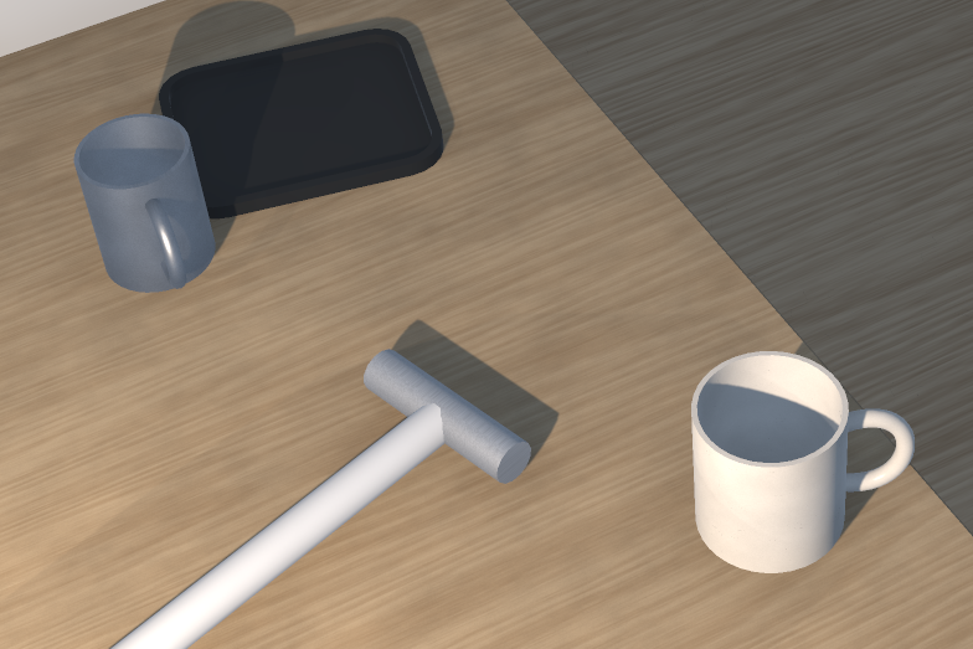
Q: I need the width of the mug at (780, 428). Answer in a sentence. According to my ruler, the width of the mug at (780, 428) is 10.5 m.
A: That 10.5 m doesn't fit this picture. I'd estimate 10.5 centimetres.
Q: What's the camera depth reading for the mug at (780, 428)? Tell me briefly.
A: Close to 116.5 centimetres.
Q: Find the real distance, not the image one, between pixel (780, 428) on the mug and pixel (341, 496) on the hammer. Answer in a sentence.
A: I'd say 24.2 centimetres.
